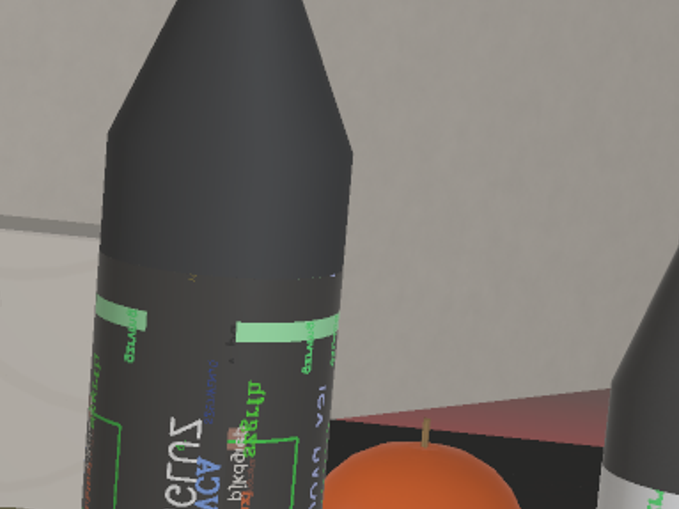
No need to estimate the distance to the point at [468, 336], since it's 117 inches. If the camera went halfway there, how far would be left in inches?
58.5 inches

